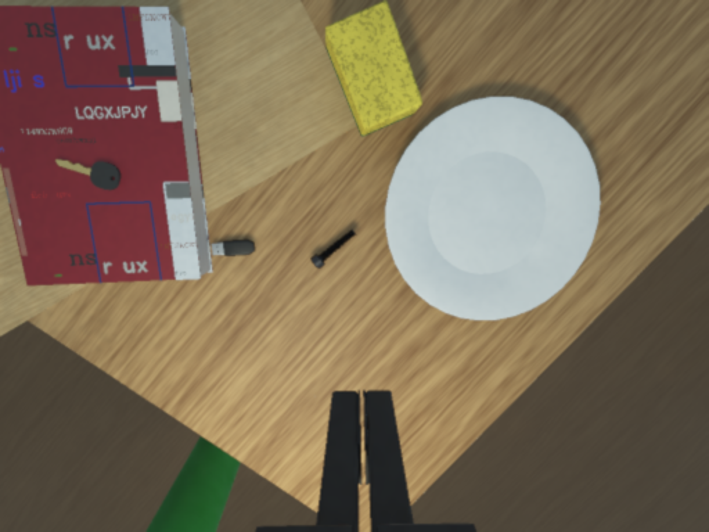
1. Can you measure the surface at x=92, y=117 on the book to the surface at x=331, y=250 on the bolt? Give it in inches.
9.4 in.
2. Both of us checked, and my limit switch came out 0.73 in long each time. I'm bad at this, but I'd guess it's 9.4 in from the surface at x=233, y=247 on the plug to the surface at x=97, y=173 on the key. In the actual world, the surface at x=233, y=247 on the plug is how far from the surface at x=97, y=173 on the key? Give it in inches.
5 in.
